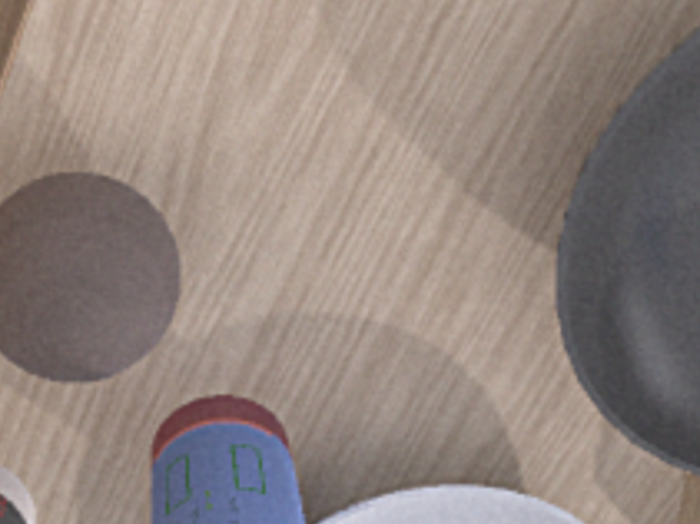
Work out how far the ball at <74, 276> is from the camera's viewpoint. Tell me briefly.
It's 314 mm away.
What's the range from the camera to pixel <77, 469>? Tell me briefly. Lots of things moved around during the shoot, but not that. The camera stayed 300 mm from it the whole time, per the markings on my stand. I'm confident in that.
It's 300 mm away.
